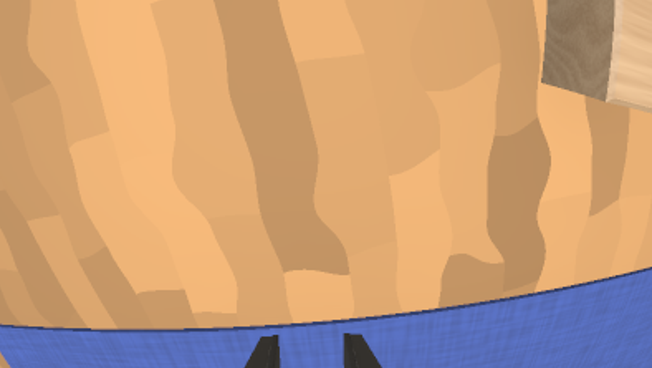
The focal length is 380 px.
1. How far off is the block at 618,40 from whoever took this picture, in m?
The depth is 0.053 metres.
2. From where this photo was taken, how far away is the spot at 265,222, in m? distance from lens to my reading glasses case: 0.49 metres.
The spot at 265,222 sits about 0.093 metres away.
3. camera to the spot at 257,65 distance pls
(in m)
Around 0.079 metres.
